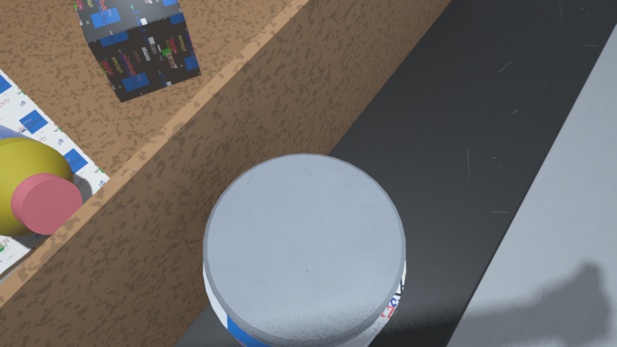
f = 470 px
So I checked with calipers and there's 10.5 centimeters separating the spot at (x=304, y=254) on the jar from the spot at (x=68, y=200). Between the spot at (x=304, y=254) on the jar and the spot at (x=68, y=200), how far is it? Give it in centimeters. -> 10.5 centimeters.
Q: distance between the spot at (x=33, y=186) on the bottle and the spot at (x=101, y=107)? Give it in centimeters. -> Approximately 11.8 centimeters.
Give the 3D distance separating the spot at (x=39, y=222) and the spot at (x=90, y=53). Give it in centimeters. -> Approximately 15.9 centimeters.
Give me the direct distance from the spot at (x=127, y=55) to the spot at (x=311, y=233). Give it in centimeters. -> Approximately 17.4 centimeters.
